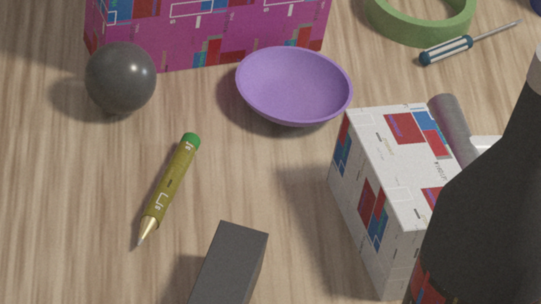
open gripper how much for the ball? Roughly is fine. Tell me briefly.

Around 6 centimeters, I'd say.

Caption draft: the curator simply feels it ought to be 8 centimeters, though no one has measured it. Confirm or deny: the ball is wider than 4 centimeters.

yes

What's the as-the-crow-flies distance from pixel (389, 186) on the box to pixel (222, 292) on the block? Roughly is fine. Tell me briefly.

It comes to 14 centimeters.

